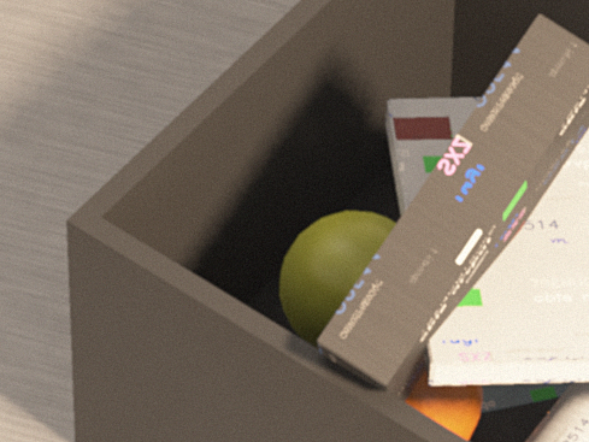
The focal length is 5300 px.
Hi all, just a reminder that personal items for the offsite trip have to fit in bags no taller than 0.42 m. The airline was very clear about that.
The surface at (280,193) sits 2.6 m from the camera.
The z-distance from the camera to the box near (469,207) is 2.39 m.
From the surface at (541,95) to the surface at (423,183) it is 0.12 m.
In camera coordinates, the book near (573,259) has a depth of 2.46 m.
